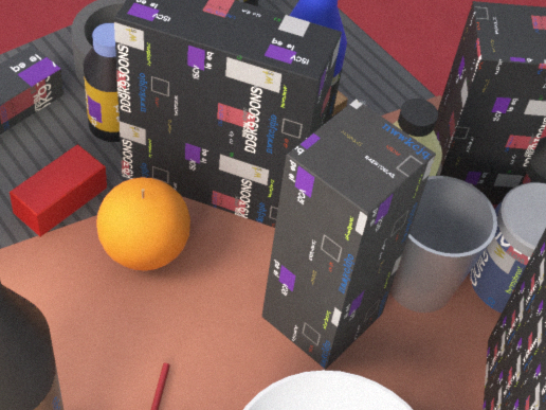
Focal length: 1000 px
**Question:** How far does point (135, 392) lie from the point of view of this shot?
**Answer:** 800 millimetres.

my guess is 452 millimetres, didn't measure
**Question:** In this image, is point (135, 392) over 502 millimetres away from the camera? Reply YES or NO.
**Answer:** YES.

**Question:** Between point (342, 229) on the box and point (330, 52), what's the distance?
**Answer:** 158 millimetres.

